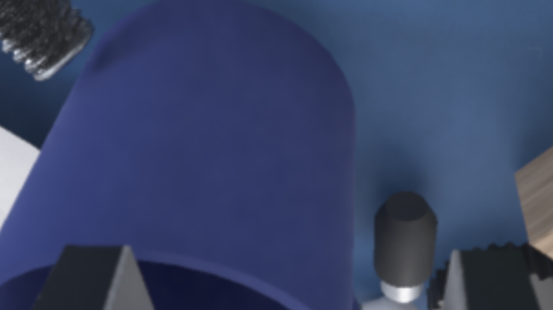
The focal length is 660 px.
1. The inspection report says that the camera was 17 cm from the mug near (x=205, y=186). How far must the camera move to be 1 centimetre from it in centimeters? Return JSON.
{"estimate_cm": 16}
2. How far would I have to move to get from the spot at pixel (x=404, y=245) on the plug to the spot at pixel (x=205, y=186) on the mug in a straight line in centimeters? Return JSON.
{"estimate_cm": 13}
